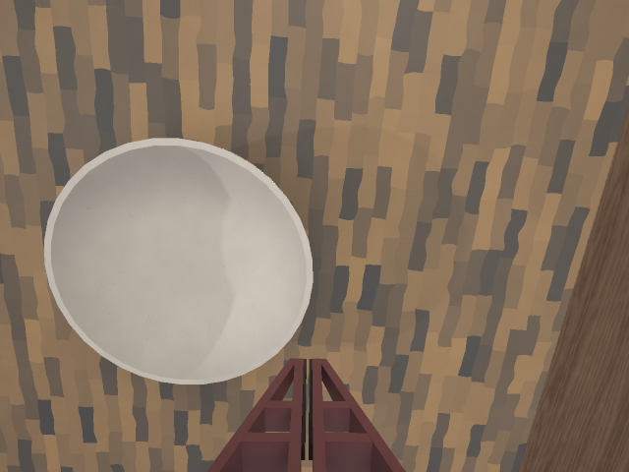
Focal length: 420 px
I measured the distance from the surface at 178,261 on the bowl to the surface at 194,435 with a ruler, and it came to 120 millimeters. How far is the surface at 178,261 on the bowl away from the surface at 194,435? 120 millimeters
